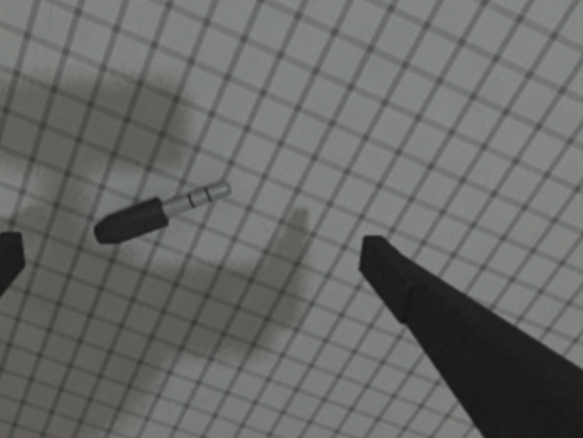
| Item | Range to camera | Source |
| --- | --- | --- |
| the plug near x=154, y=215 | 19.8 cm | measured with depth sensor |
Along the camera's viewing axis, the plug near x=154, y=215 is 19.8 cm out.
